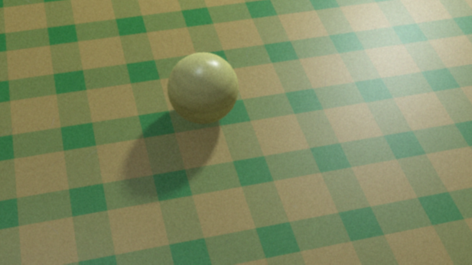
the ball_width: 4 centimeters
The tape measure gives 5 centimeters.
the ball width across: 5 centimeters
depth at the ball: 51 centimeters
